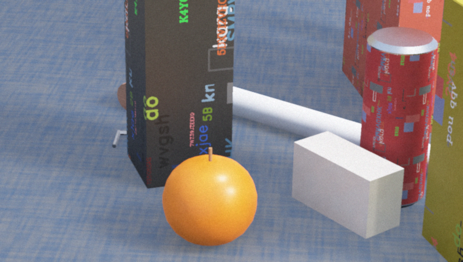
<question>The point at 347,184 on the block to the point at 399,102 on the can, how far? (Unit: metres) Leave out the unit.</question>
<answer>0.072</answer>
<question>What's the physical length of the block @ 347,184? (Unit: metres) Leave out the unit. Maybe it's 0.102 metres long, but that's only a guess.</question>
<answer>0.094</answer>
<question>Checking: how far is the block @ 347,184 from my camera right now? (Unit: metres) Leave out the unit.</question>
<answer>0.886</answer>
